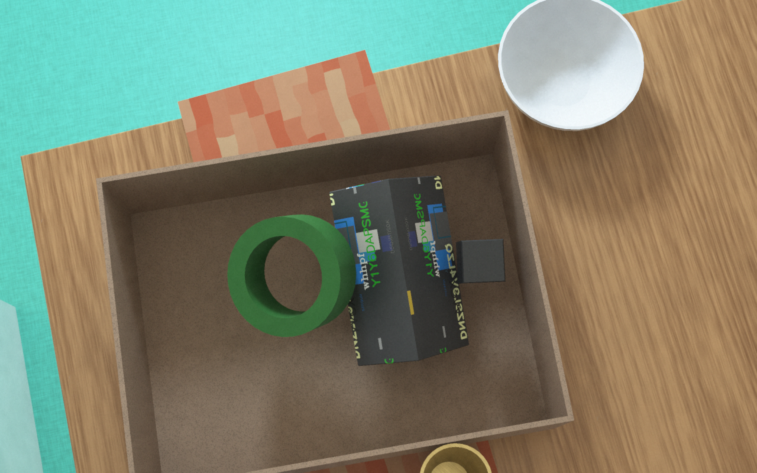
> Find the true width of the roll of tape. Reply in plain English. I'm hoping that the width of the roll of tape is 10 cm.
About 11.9 cm.
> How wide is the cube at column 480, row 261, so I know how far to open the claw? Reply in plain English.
I'd say 4.5 cm.
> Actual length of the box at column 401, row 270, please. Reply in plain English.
around 16.8 cm
